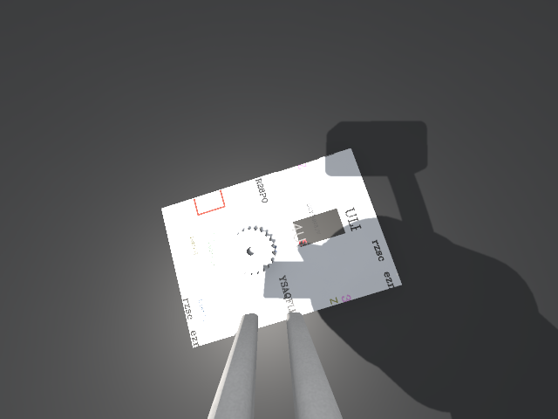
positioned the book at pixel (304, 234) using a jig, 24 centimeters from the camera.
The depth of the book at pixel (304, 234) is 24 centimeters.
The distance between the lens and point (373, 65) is 27.2 centimeters.
